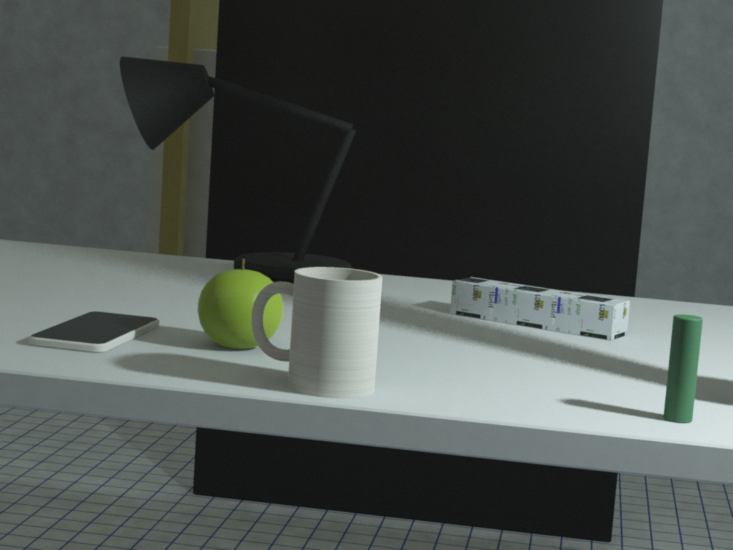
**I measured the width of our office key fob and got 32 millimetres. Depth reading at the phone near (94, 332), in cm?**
133.1

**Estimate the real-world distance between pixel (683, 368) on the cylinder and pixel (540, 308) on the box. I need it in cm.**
39.4

